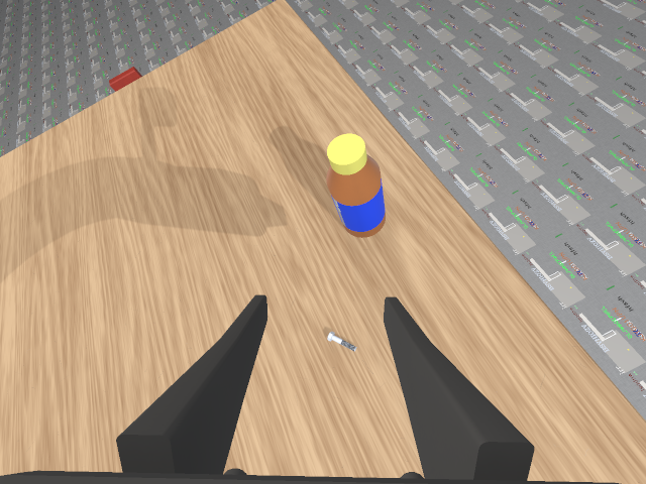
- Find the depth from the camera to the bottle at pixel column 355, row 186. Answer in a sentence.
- Measured from the camera, the bottle at pixel column 355, row 186 is 25 centimeters away.
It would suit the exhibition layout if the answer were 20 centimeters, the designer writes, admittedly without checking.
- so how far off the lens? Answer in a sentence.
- Relative to the camera, the bottle at pixel column 355, row 186 sits at a depth of 25 centimeters.
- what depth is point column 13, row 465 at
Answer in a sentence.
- In camera coordinates, point column 13, row 465 has a depth of 33 centimeters.
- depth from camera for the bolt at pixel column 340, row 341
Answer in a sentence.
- Measured from the camera, the bolt at pixel column 340, row 341 is 29 centimeters away.
